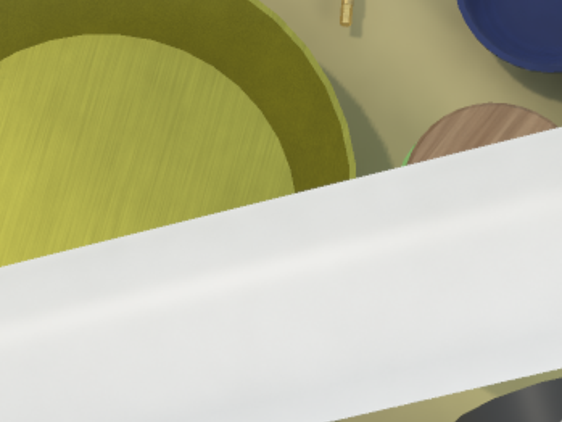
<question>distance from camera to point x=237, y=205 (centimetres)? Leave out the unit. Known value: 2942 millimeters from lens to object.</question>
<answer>294.2</answer>
